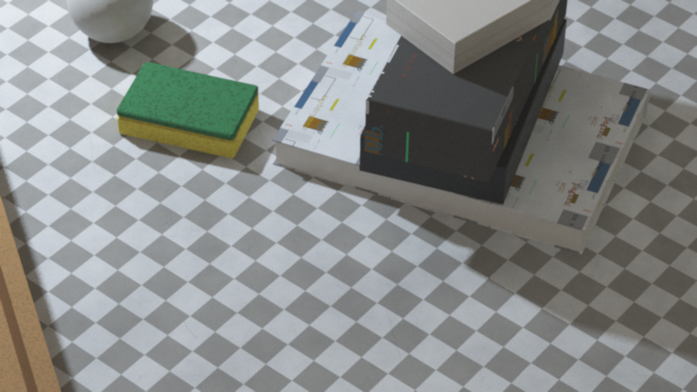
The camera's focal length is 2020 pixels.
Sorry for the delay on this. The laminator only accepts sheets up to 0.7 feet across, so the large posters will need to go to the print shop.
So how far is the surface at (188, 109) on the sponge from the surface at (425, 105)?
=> 0.7 feet
